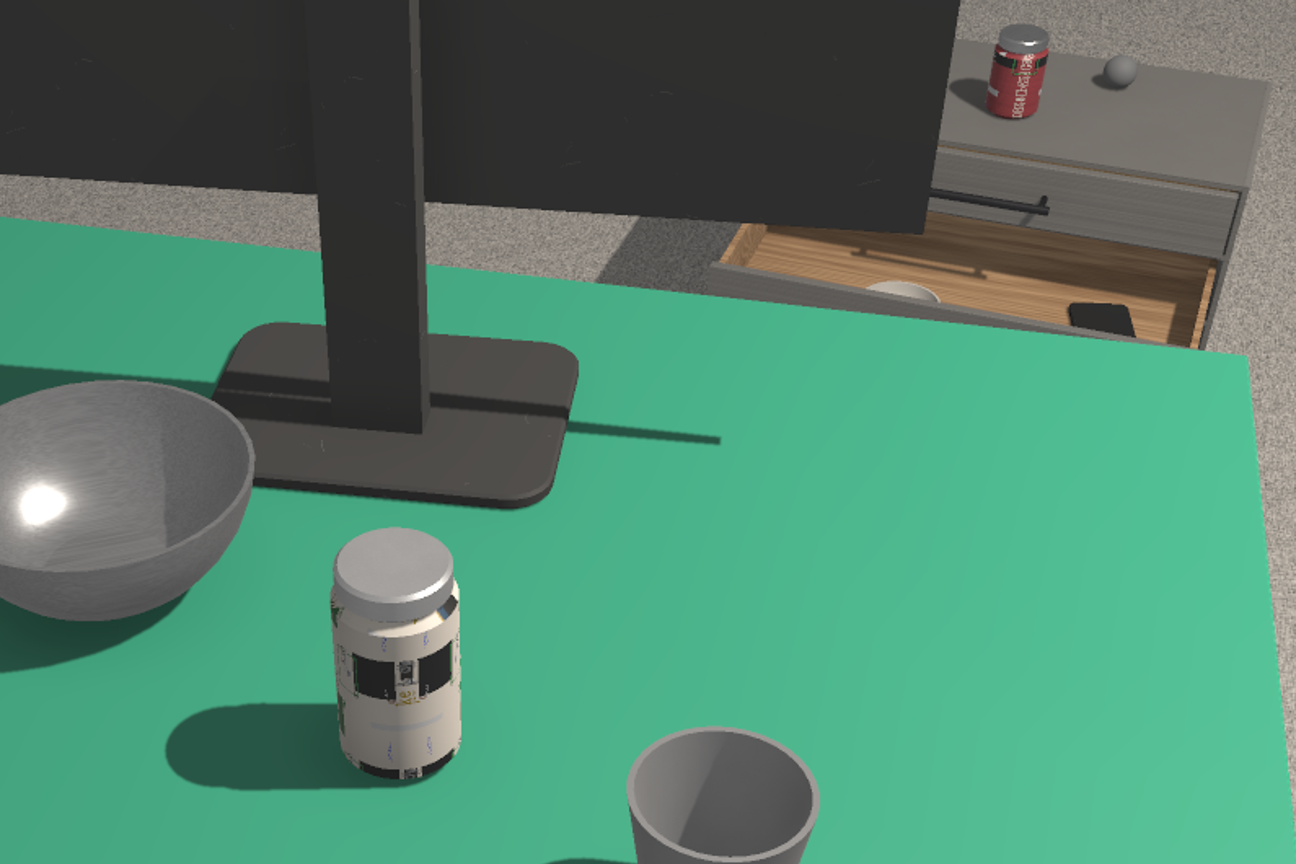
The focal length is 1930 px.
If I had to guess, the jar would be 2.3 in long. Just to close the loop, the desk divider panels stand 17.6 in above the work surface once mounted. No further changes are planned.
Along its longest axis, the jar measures 4.8 in.
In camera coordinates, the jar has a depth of 34.7 in.
